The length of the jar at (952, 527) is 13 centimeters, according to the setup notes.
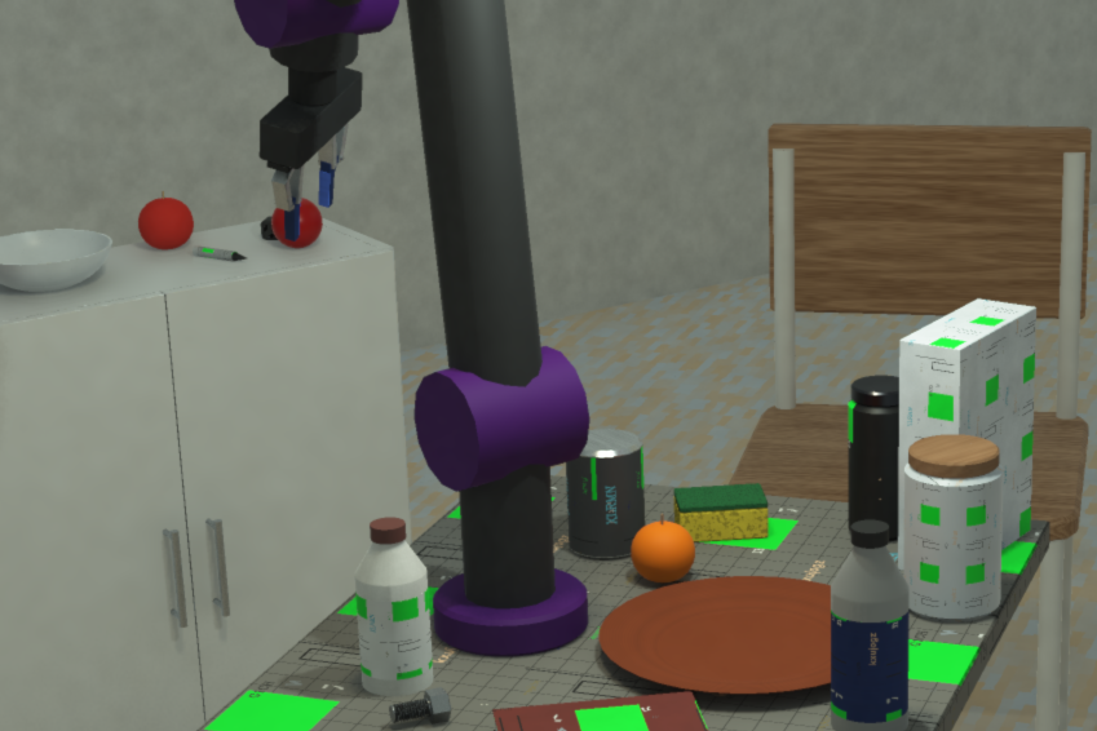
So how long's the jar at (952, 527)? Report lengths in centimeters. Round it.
13
